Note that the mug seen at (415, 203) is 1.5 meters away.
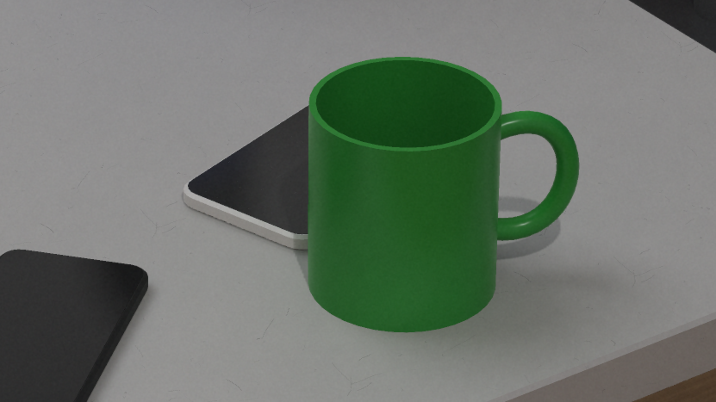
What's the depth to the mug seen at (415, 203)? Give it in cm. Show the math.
Depth ~ 150.0 cm, as given
So the depth is 150.0 cm.
